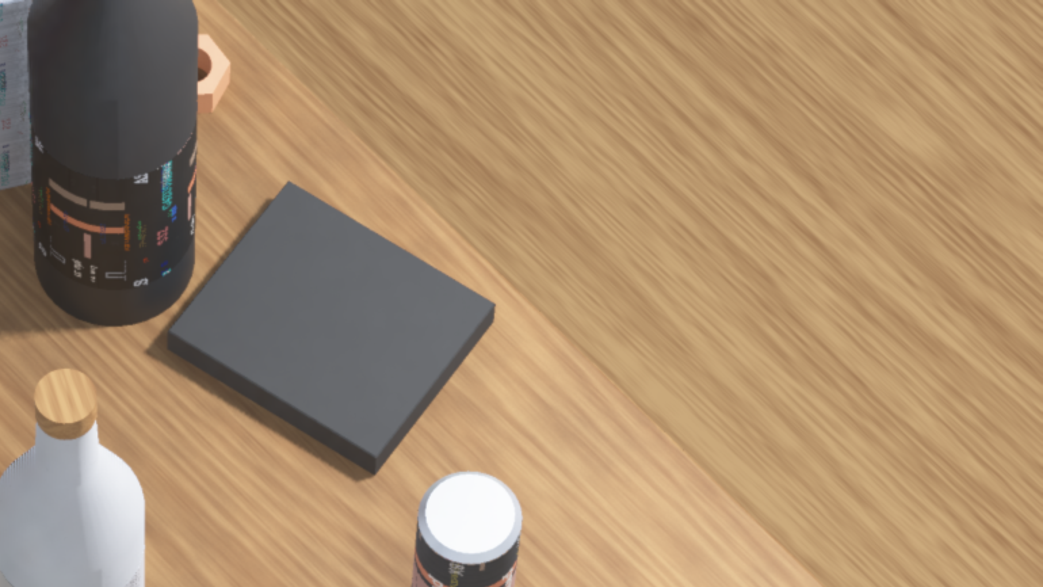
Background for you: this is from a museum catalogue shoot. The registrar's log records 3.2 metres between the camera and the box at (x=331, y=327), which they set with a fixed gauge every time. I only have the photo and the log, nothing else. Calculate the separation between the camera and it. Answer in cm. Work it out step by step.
Depth = 320.0 cm, as given
There's nothing to calculate: the depth is 320.0 cm.
